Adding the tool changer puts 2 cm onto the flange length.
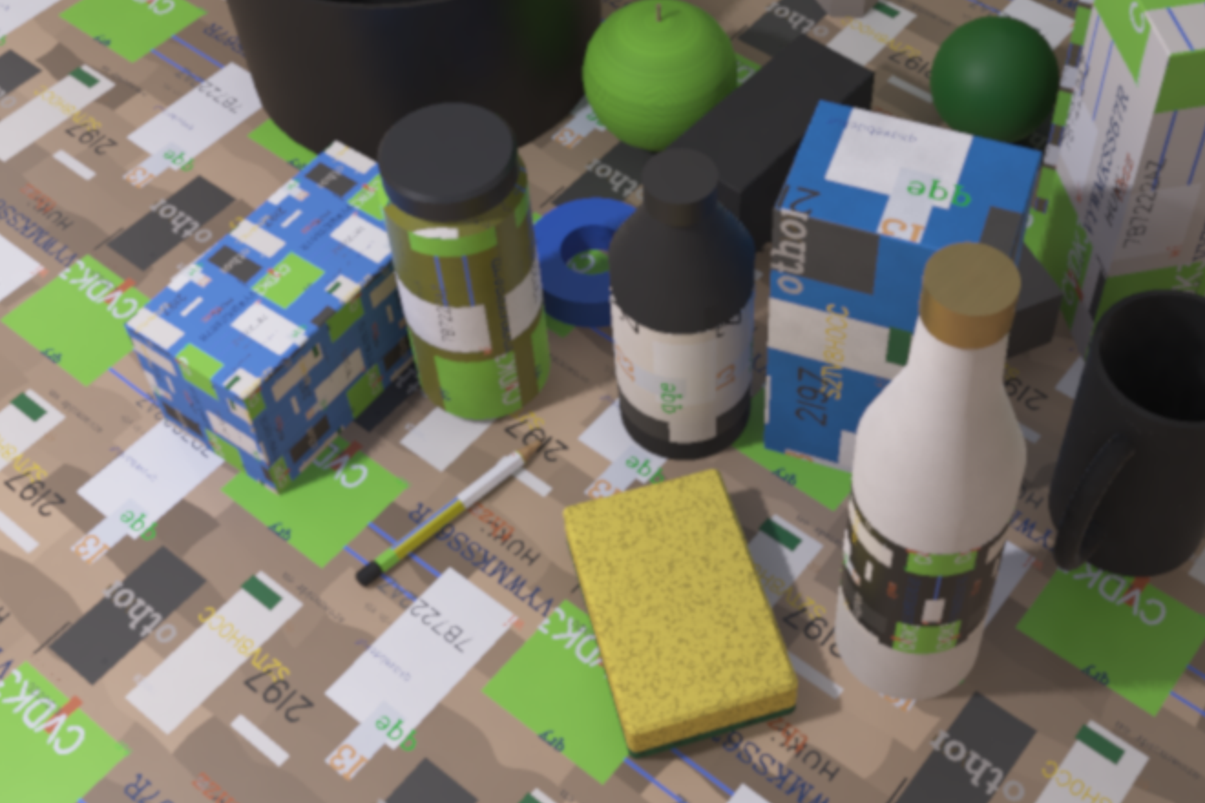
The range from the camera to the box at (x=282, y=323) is 70.7 cm.
